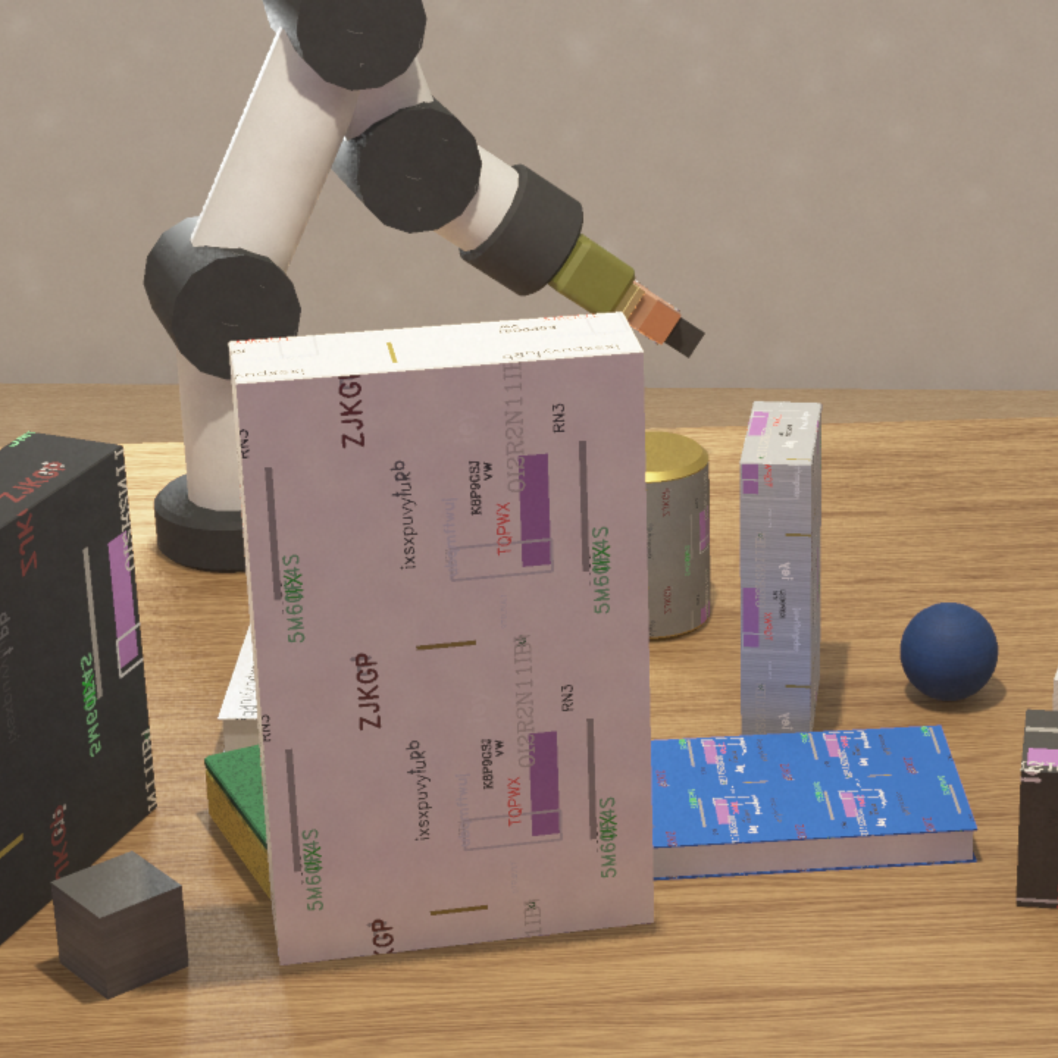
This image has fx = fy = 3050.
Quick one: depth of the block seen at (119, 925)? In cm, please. 146
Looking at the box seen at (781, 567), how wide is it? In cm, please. 4
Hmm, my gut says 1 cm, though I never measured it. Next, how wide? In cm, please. 4
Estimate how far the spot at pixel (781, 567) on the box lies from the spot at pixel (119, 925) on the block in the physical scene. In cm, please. 41
